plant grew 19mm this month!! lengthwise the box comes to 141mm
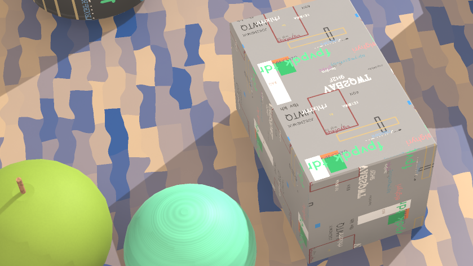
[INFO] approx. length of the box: 141mm
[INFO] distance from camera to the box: 508mm
